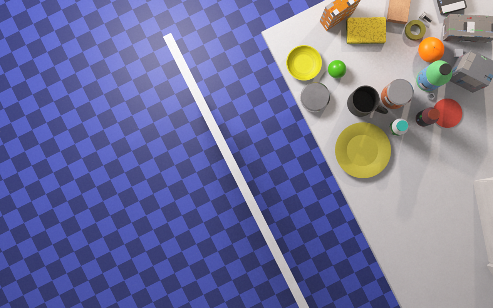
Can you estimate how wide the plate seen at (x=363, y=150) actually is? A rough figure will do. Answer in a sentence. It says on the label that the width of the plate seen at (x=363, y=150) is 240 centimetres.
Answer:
About 16 centimetres, going by the photo. Is 240 centimetres a typo?
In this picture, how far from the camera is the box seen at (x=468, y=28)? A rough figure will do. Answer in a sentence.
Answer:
The camera is 225 centimetres from the box seen at (x=468, y=28).
